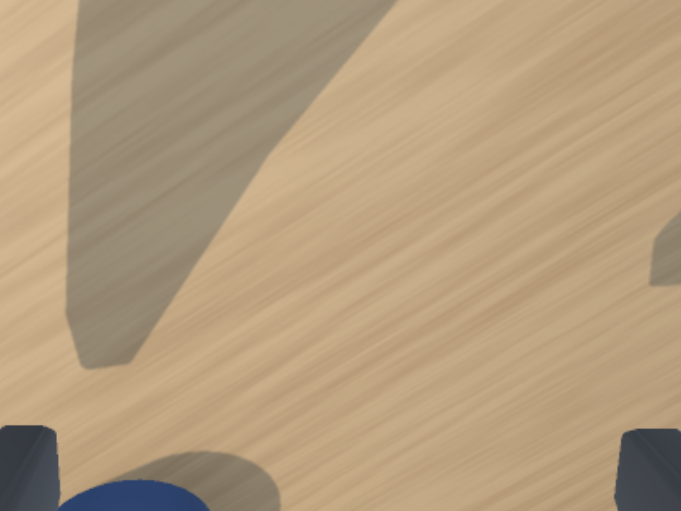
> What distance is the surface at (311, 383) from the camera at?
about 15.1 centimetres
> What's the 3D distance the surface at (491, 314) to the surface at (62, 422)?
about 7.6 centimetres
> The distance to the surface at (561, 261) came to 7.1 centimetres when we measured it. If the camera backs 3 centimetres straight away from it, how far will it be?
10.1 centimetres
